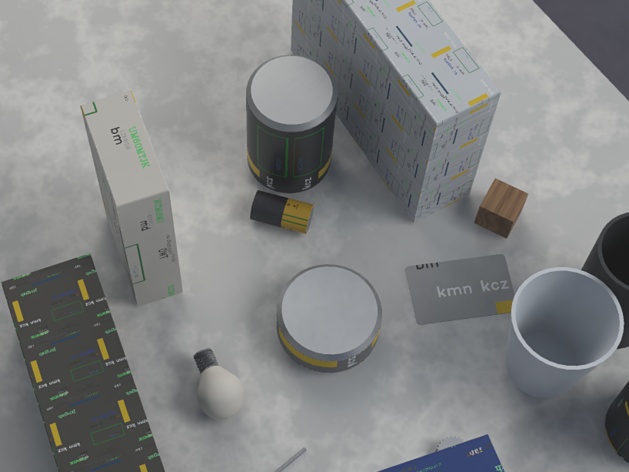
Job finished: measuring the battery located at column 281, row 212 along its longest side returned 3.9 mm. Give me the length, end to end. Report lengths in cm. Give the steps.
3.9 mm can't be right, so I'll go by the picture.
Depth ≈ 105.4 cm
Edges: (252, 204), (310, 219)
Size in pixels = √((310 - 252)² + (219 - 204)²) = 60 px
Focal length ≈ 1250 px
Physical size = depth · size in pixels / focal length = 105.4 · 60 / 1250 = 5.1 cm
